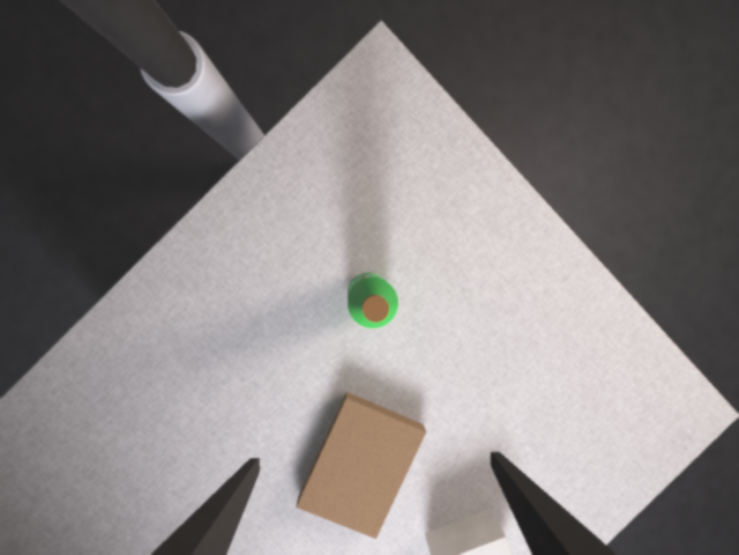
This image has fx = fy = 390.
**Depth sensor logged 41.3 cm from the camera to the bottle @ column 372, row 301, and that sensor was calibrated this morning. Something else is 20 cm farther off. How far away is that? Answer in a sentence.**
Going by the figure you gave, it's 61.3 cm.

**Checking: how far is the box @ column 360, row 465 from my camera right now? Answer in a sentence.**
The distance from the camera to the box @ column 360, row 465 is 56 cm.

